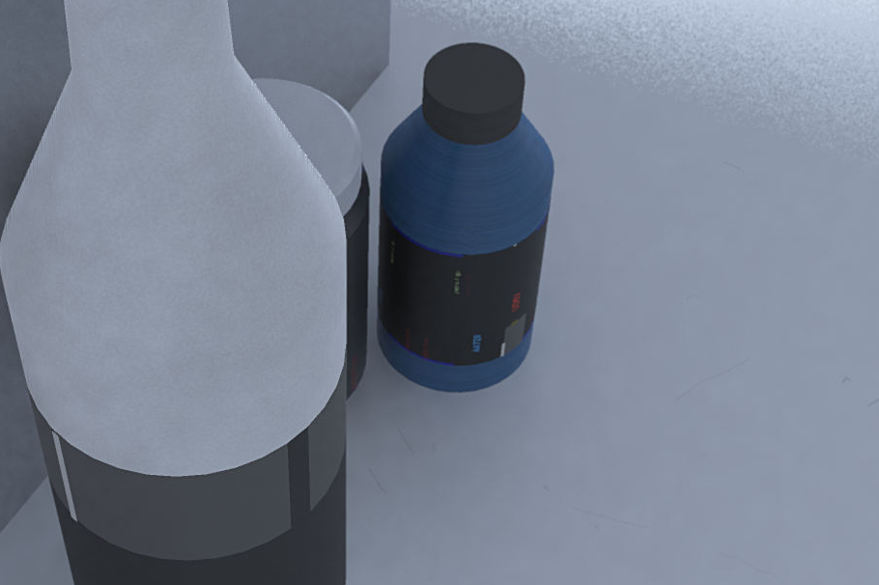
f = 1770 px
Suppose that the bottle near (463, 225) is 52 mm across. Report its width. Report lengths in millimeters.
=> 52 mm
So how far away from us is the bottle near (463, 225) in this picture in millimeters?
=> 534 mm
